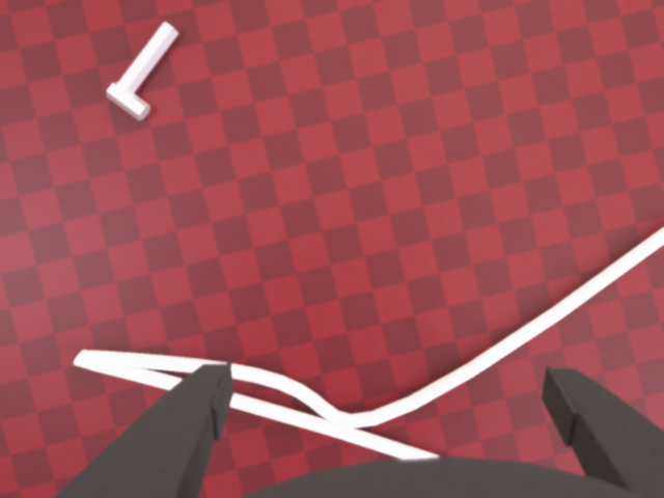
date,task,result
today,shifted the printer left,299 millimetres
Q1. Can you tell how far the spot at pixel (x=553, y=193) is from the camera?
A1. Approximately 228 millimetres.

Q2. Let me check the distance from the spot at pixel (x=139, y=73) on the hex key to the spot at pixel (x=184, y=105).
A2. Approximately 20 millimetres.

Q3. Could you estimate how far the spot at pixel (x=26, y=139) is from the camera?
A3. Approximately 219 millimetres.

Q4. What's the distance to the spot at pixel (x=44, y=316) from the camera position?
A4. Approximately 219 millimetres.

